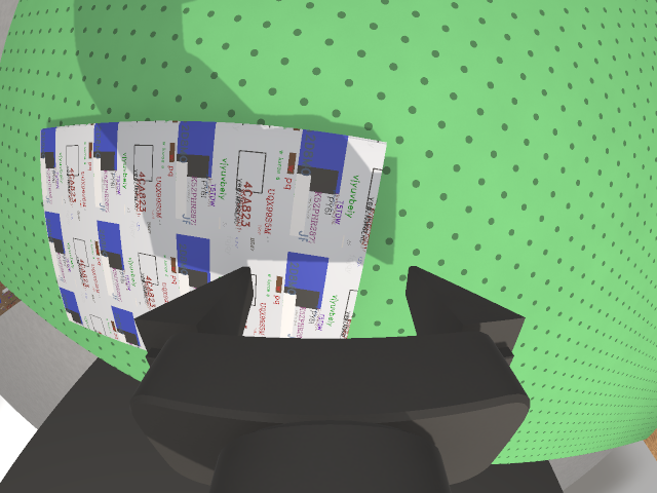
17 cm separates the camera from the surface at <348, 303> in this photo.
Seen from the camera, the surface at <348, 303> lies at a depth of 17 cm.
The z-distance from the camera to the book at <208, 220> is 15.5 cm.
